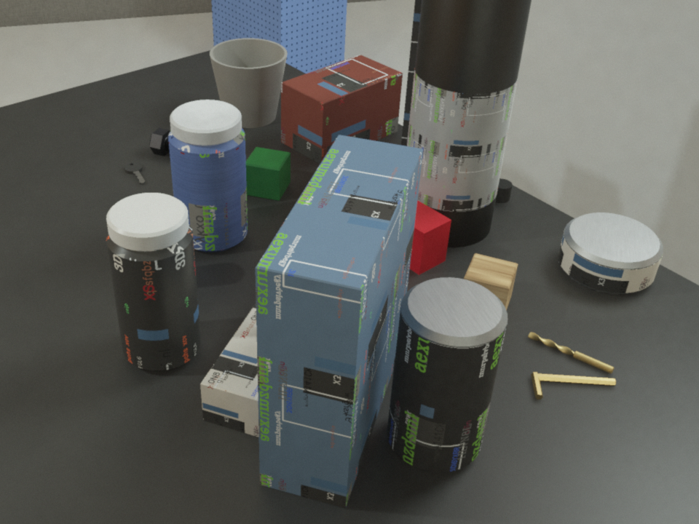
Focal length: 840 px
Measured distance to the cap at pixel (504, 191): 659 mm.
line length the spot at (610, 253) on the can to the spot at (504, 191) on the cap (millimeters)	116
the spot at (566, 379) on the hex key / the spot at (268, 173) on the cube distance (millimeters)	271
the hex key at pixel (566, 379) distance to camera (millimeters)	504
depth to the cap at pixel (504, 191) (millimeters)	659
